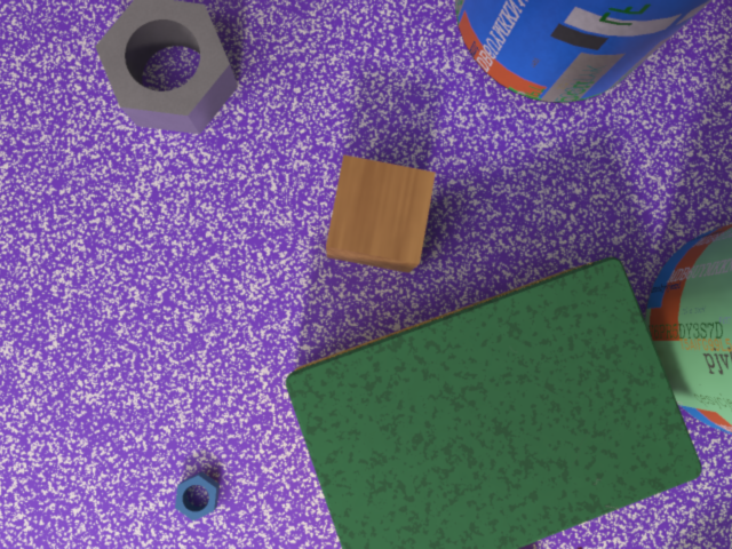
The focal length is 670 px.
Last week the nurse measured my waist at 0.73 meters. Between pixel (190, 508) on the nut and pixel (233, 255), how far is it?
About 0.086 meters
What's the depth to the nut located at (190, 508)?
About 0.224 meters
